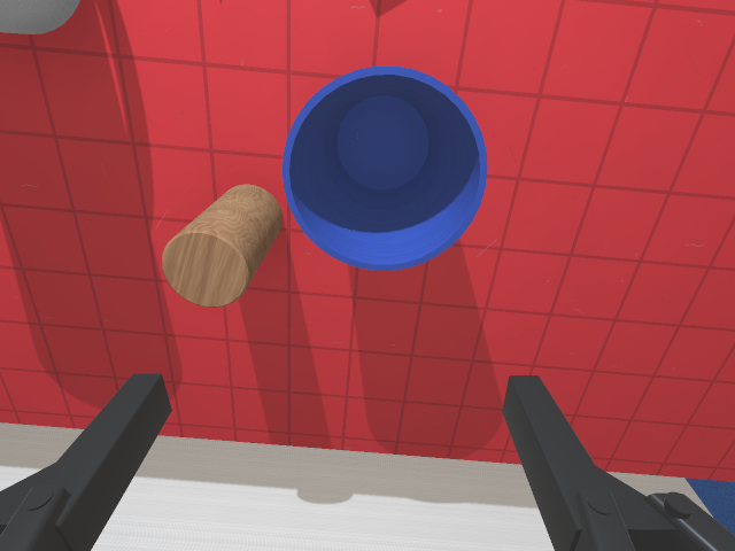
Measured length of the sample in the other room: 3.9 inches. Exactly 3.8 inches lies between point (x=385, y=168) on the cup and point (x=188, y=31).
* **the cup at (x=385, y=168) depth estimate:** 7.4 inches
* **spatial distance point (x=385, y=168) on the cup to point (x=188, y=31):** 3.8 inches
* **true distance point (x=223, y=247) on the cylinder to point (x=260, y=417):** 6.2 inches
